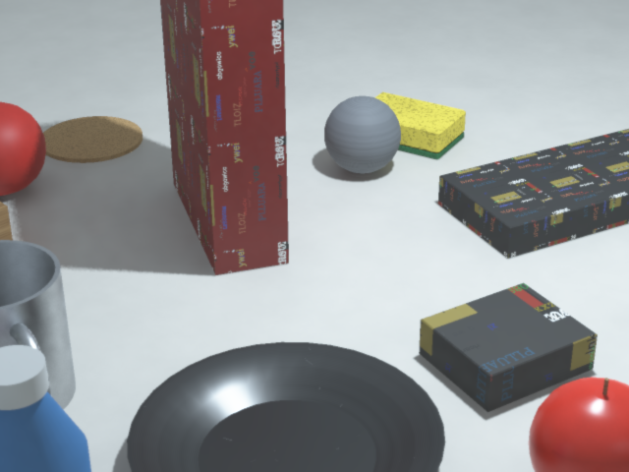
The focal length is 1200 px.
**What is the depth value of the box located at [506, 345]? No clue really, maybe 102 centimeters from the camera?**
77 centimeters.

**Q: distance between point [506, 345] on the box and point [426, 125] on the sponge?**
35 centimeters.

